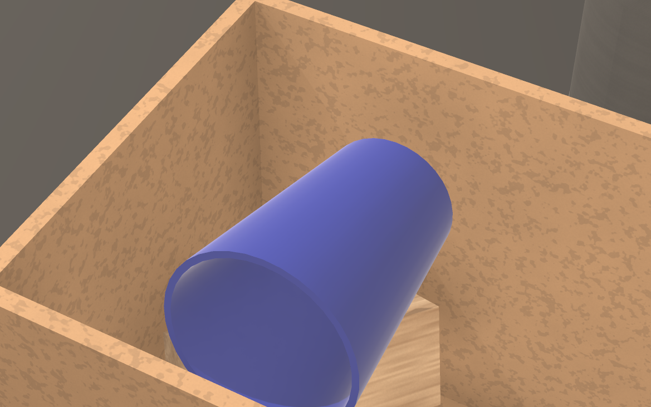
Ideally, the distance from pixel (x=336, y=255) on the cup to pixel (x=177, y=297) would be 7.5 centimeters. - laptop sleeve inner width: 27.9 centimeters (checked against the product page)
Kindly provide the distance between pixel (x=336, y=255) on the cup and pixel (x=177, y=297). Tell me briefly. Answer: Between pixel (x=336, y=255) on the cup and pixel (x=177, y=297), the distance is 6.6 centimeters.
